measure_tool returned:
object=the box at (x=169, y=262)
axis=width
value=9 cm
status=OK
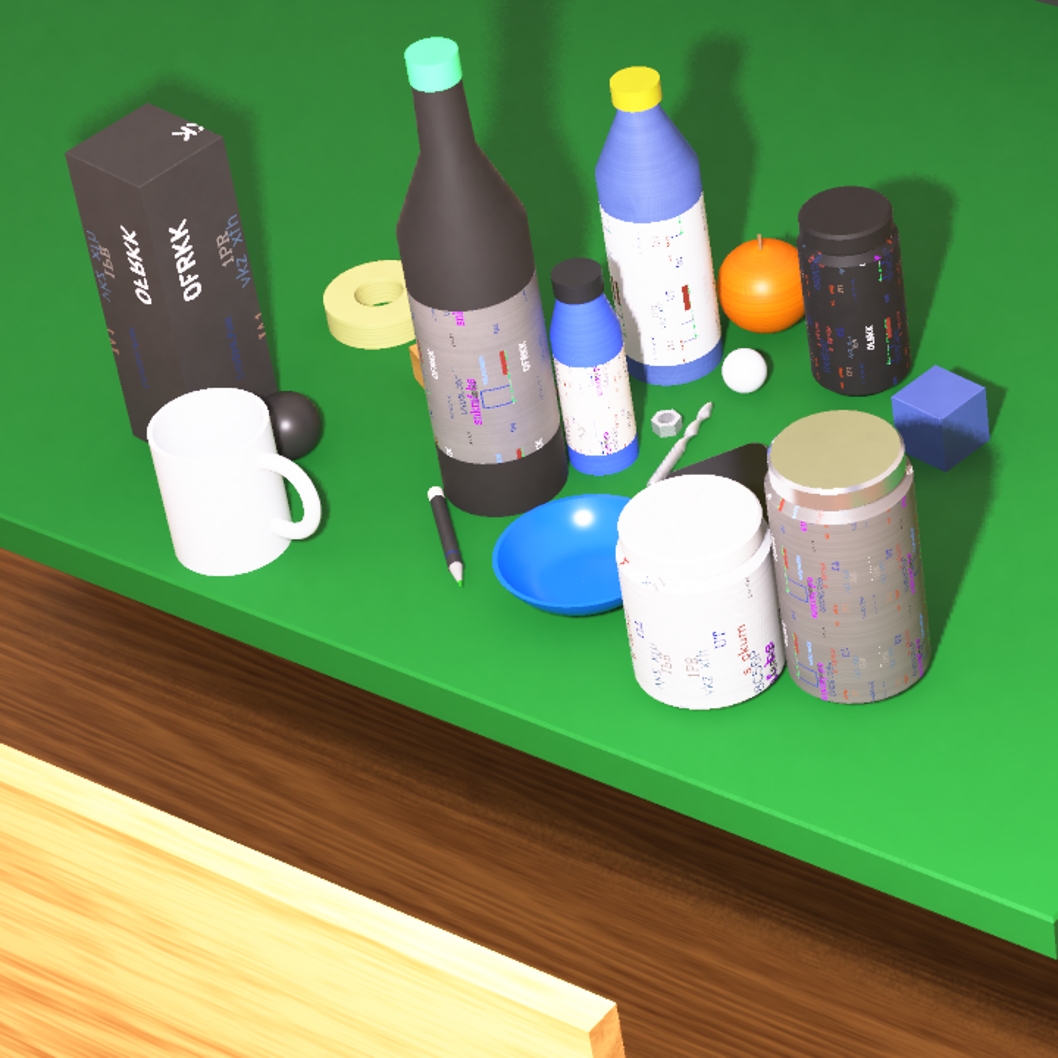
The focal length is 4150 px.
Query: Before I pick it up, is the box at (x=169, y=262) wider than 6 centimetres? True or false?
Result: True
